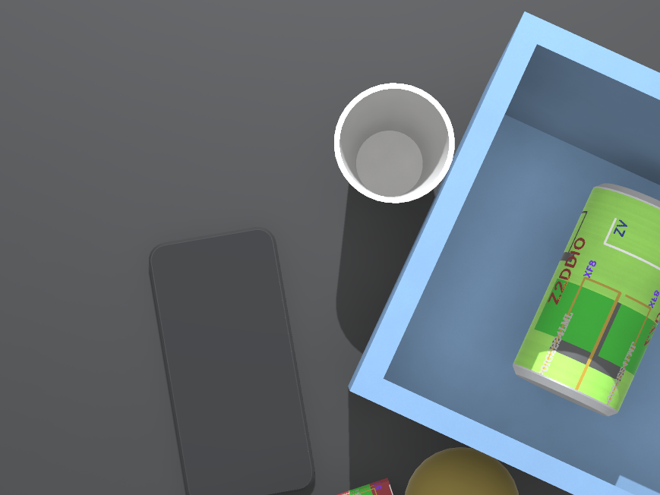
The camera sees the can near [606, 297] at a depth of 97.7cm.
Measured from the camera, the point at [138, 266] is 104.9cm away.
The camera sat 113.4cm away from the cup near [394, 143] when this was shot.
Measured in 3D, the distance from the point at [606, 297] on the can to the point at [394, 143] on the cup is 17.8cm.
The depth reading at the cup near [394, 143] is 113.4cm.
